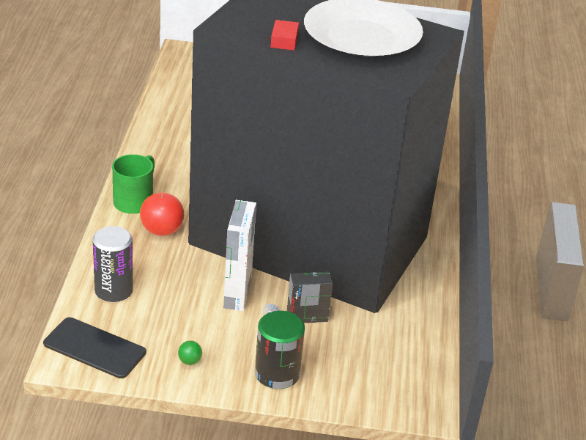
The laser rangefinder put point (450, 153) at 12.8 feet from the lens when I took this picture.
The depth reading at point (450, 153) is 12.8 feet.
